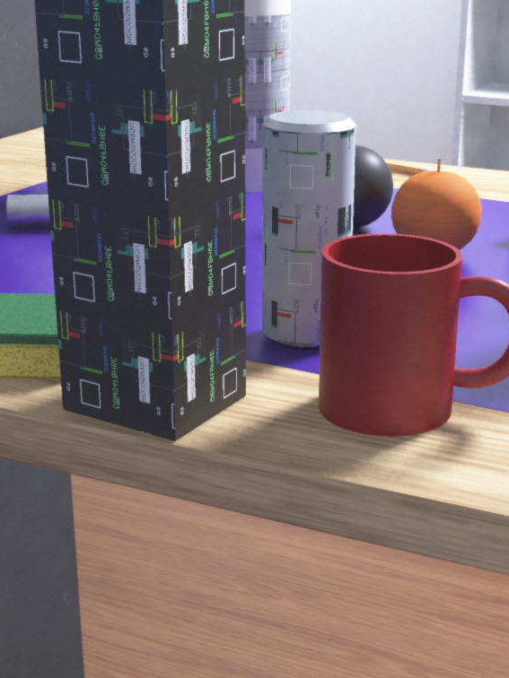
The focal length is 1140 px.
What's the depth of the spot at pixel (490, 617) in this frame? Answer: Approximately 183.7 centimeters
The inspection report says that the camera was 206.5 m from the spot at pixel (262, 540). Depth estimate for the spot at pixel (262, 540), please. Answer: I think there's been a mix-up: it looks like 206.5 centimeters, not 206.5 m.
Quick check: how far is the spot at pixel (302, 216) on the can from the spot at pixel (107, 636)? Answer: Approximately 130.1 centimeters
